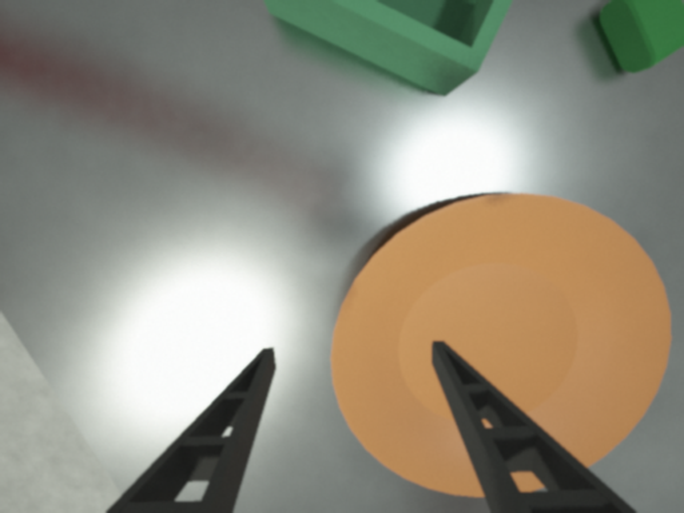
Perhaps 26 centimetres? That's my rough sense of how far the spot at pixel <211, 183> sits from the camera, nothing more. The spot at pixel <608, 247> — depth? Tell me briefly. Maybe 20.6 centimetres.
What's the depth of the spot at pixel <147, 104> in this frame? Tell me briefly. I'd say 20.8 centimetres.
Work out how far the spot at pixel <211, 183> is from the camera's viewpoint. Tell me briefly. Its depth is about 21.8 centimetres.
